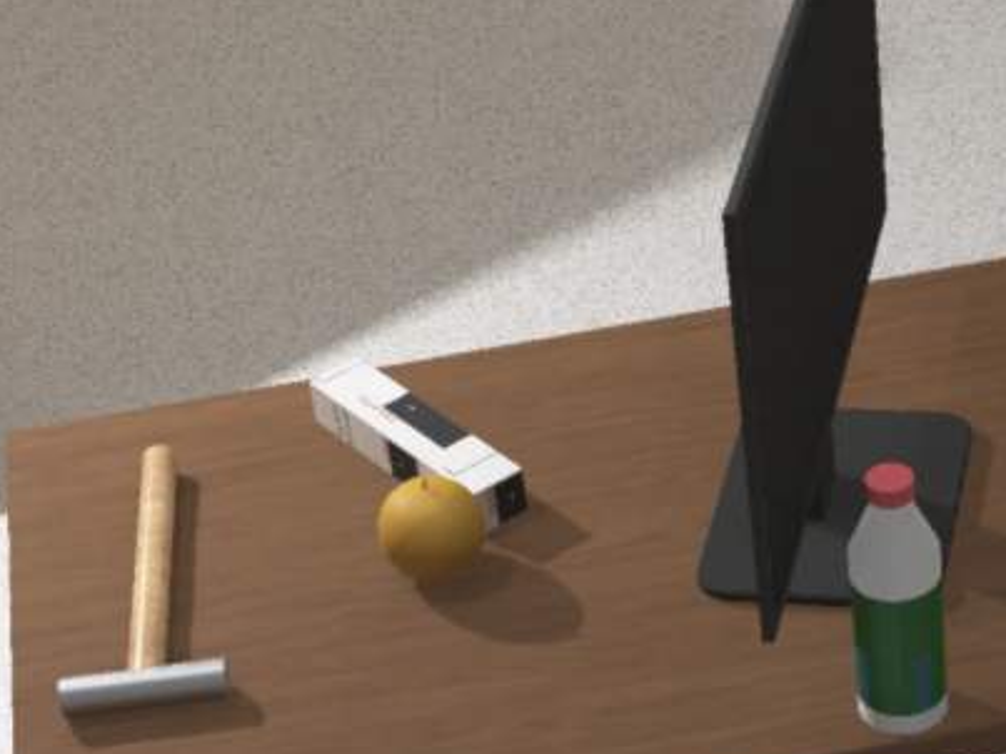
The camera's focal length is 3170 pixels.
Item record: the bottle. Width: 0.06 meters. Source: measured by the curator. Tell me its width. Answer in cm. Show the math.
True span ≈ 6.0 cm (as stated)
So the width is 6.0 cm.
